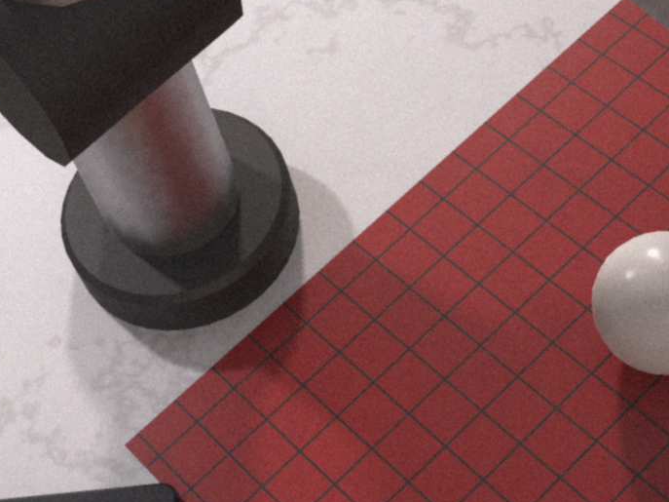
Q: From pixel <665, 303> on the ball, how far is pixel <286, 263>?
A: 21.2 cm.
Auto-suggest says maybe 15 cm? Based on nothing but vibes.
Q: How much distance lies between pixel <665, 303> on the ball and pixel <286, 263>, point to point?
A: 21.2 cm.
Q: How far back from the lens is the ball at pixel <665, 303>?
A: 69.7 cm.
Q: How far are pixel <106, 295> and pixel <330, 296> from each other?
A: 11.8 cm.
